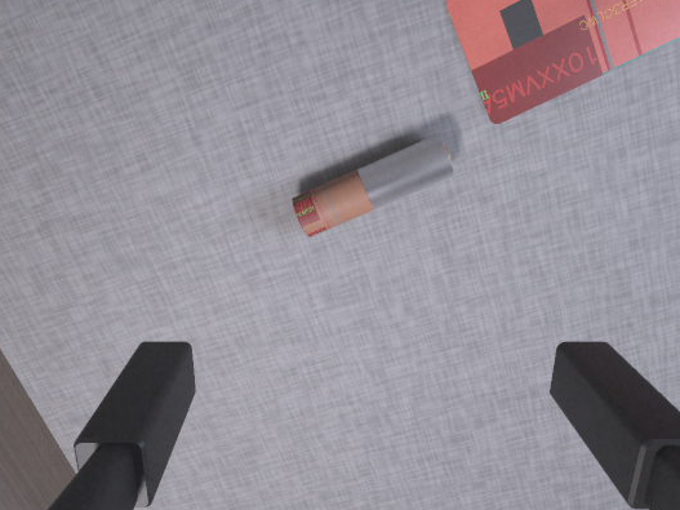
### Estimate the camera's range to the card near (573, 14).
20.2 centimetres

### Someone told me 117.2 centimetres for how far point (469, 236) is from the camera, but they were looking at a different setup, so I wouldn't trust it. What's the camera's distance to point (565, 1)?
20 centimetres

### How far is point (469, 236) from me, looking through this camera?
23.3 centimetres

